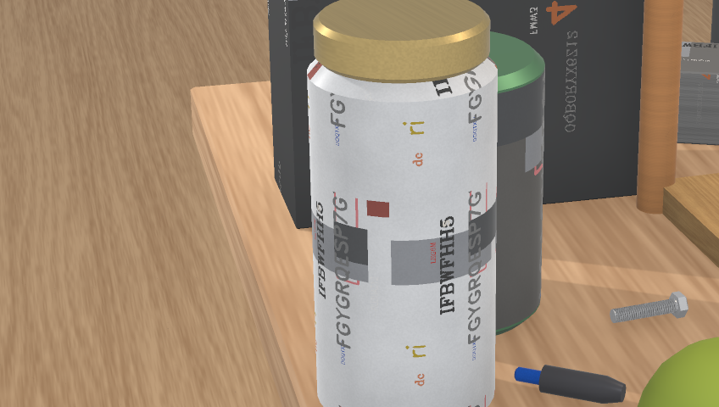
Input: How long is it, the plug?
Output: Around 4.3 cm, longest side.
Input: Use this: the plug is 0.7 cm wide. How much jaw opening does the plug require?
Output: 0.7 cm, going by the figure you gave.
